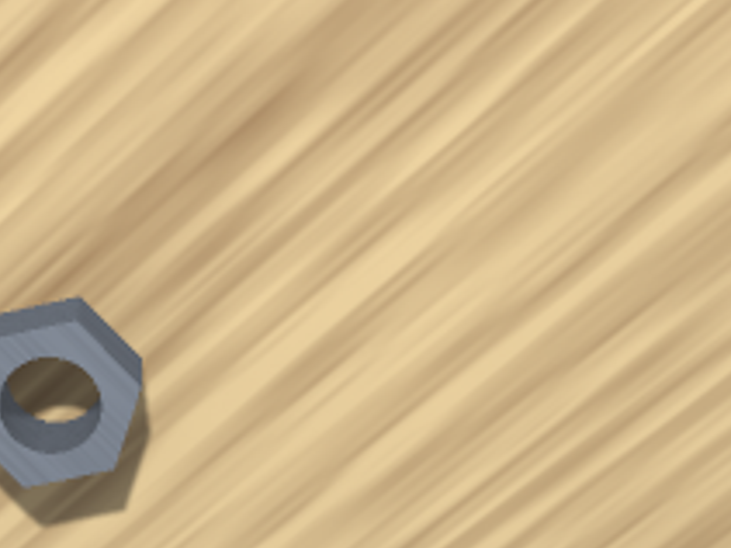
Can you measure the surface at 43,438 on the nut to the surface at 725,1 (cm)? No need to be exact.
16

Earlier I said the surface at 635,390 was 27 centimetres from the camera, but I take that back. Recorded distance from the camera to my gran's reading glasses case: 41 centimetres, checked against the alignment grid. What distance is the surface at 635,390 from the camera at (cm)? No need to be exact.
29

